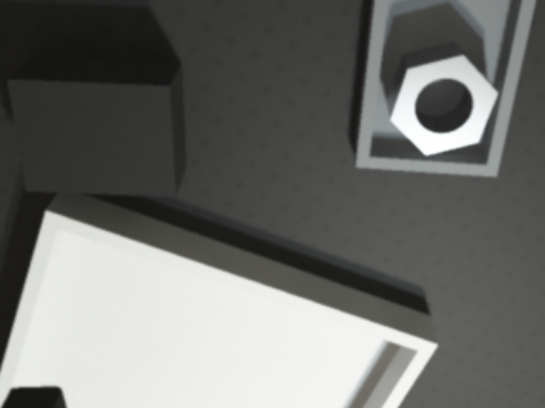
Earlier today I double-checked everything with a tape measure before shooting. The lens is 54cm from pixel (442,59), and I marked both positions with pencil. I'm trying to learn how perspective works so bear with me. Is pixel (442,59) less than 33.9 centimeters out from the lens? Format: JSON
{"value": false}
